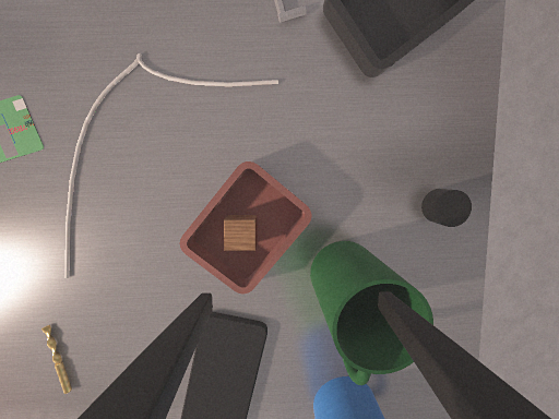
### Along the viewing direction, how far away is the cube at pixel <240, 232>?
24.9cm

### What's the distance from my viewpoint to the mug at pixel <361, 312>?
26.9cm

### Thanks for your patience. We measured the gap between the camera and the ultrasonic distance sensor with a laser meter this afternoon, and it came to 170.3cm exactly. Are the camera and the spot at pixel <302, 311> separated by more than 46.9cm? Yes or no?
no

